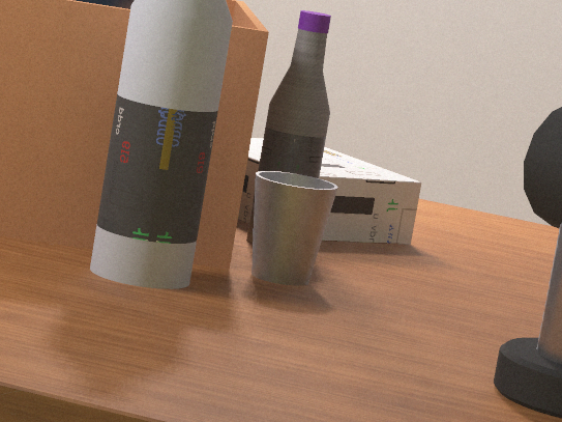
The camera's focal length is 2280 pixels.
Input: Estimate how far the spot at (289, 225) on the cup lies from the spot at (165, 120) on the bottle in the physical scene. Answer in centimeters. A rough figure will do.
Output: 18 centimetres.
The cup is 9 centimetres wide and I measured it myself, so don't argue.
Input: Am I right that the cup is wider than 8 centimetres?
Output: Yes.
